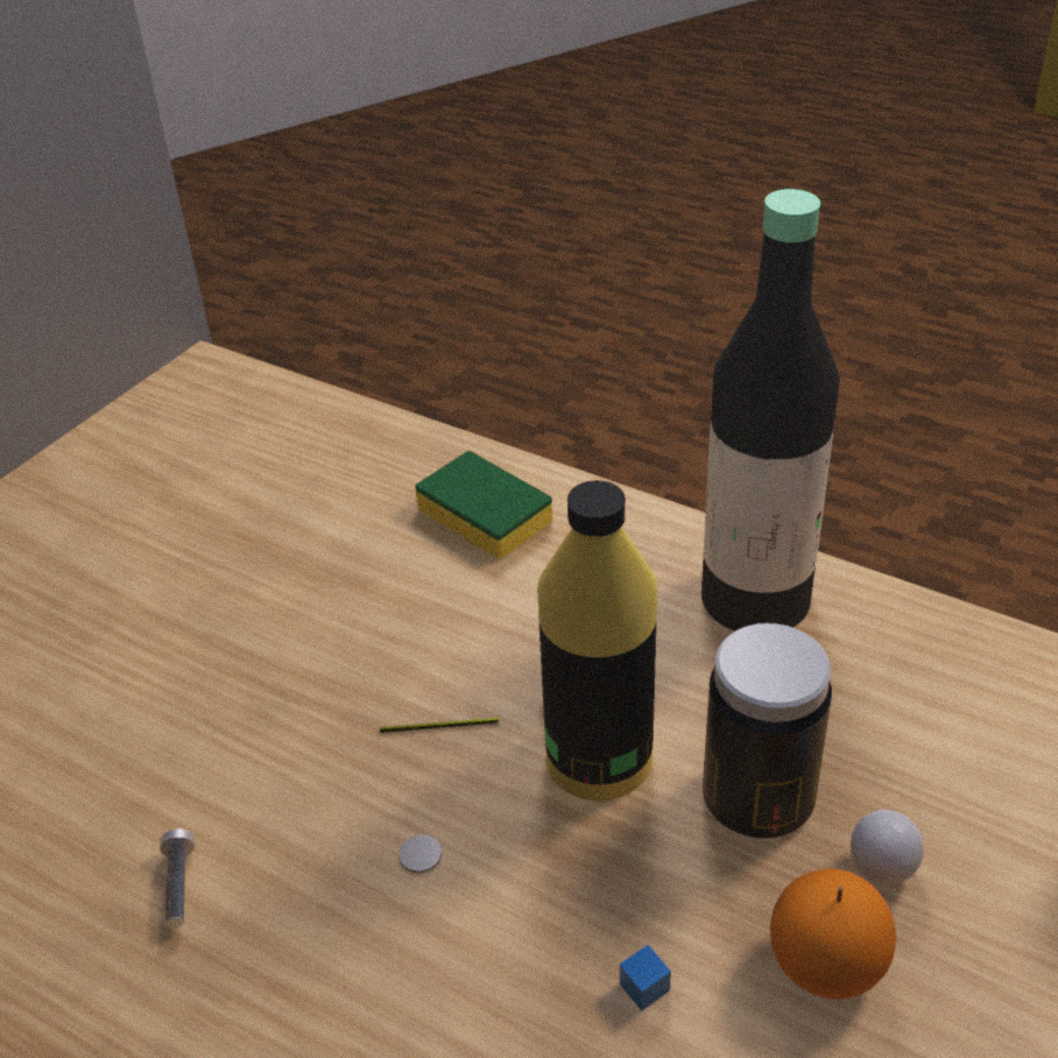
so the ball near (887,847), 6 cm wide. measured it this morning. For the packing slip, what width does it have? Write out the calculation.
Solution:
Physical size = 6.0 cm (your figure)
Answer: 6.0 cm
